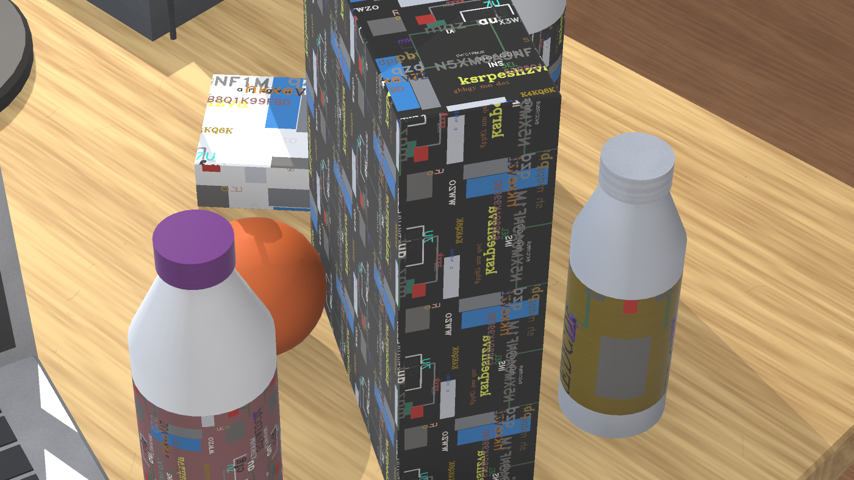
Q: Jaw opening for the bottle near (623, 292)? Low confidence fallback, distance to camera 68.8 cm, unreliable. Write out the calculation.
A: Distance from the camera ≈ 86.1 cm
Opposite edges: (567, 278), (679, 292)
Size in pixels = √((679 - 567)² + (292 - 278)²) = 113 px
Focal length ≈ 2050 px
True size = distance from the camera · size in pixels / focal length = 86.1 · 113 / 2050 = 4.7 cm
